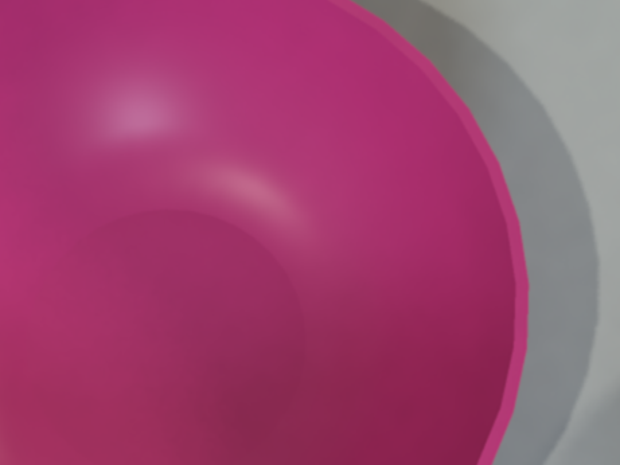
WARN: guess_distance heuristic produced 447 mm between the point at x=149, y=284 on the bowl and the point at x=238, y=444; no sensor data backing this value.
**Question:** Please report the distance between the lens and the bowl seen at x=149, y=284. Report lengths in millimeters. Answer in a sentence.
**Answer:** Relative to the camera, the bowl seen at x=149, y=284 sits at a depth of 431 mm.

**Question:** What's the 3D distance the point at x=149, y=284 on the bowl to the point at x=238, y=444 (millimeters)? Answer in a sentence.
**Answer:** Going straight from the point at x=149, y=284 on the bowl to the point at x=238, y=444 covers 48 mm.

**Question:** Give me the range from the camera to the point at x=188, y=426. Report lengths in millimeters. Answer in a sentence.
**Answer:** The camera is separated from the point at x=188, y=426 by 420 mm.

